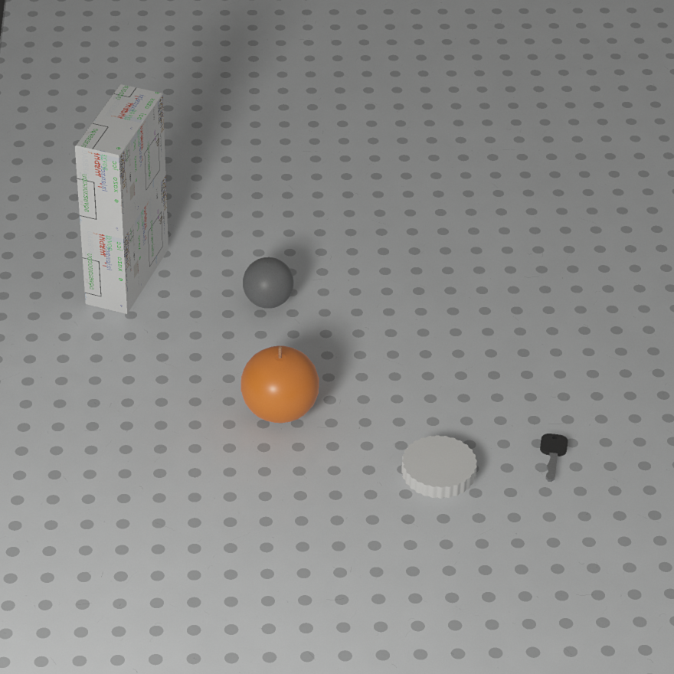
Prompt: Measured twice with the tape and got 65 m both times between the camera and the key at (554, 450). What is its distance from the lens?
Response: That 65 m doesn't fit this picture. I'd estimate 1.78 m.

